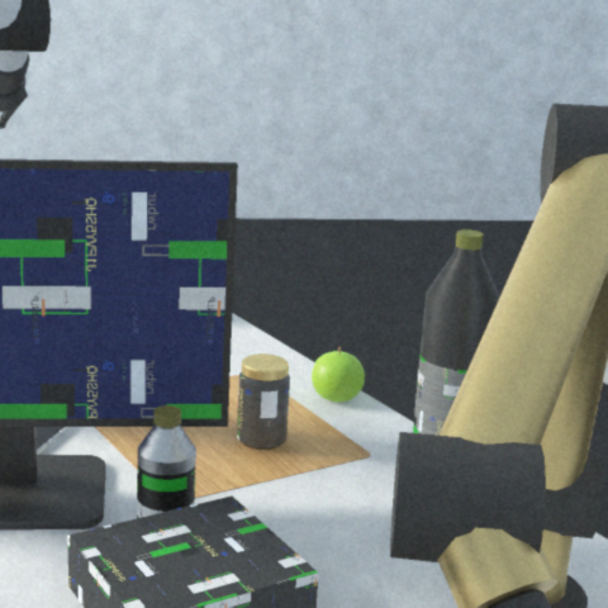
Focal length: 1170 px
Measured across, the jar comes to 0.2 ft.
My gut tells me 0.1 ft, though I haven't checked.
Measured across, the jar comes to 0.2 ft.
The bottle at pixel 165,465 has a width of 0.2 ft.
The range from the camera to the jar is 4.9 ft.
